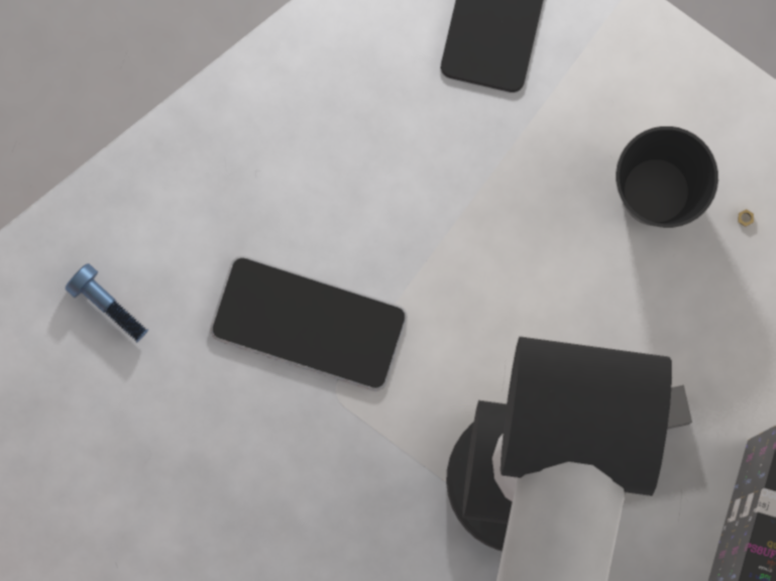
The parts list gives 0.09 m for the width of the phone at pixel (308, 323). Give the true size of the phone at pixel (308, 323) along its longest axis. Approx. 0.19 m.
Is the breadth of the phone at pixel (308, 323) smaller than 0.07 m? No.
